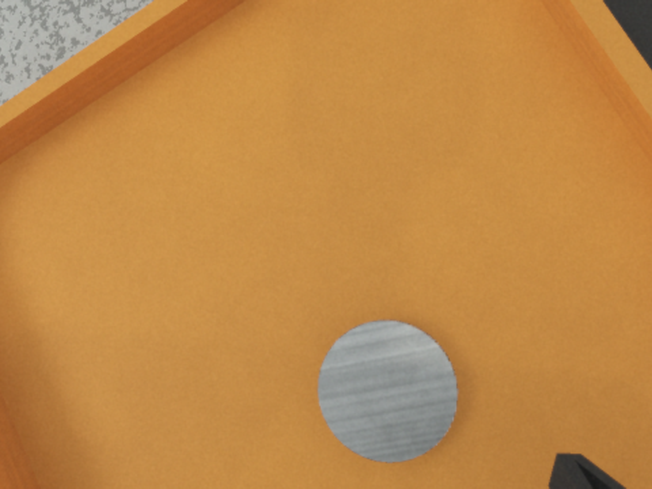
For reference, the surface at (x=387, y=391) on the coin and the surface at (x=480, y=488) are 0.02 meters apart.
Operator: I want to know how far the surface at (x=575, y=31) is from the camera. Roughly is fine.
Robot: About 0.09 meters.
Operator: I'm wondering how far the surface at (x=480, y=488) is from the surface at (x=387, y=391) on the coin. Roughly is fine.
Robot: 0.02 meters.
